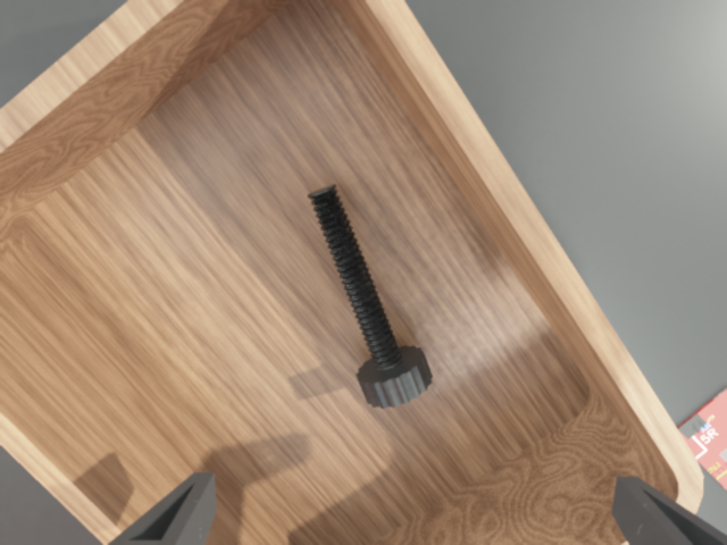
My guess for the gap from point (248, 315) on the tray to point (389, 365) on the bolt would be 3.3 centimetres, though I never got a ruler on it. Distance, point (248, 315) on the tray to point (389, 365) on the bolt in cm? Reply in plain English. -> Taking depth into account, point (248, 315) on the tray and point (389, 365) on the bolt are 4.2 centimetres apart.
